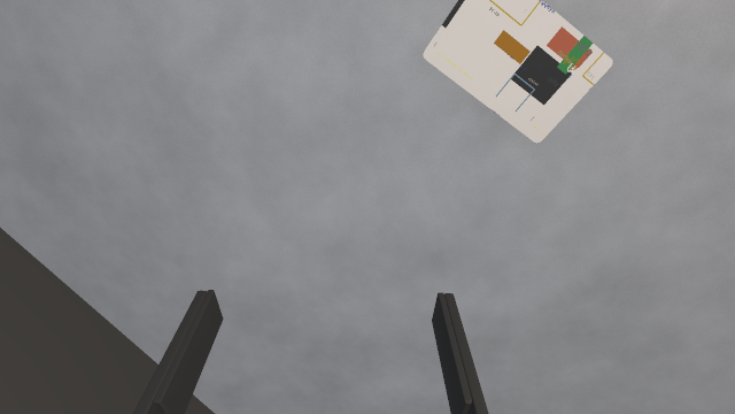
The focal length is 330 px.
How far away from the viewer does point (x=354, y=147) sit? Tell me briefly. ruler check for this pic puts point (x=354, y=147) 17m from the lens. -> Roughly 0.21m. The 17m figure must have the wrong number or unit.
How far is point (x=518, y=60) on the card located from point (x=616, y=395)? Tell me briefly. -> That's roughly 0.275m.
